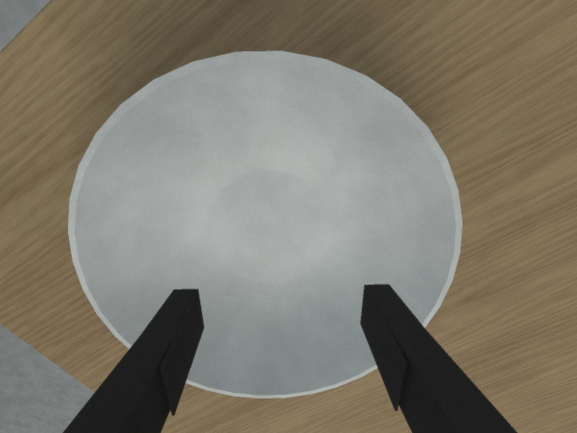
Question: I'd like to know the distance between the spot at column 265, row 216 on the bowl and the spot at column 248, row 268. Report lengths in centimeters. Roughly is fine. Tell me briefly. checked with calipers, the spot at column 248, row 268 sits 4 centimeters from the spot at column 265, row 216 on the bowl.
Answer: 4 centimeters

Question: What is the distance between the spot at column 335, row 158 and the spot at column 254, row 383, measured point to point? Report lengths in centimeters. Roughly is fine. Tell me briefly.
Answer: 15 centimeters

